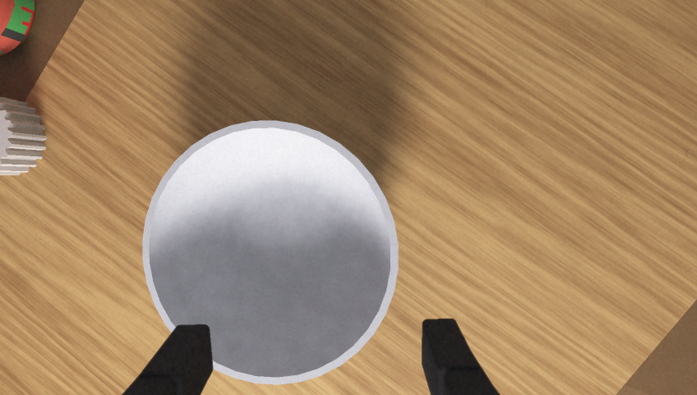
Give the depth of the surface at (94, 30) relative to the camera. 22 cm
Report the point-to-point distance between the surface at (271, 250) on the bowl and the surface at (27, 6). 17 cm
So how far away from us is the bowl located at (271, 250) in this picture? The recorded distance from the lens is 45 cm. 45 cm
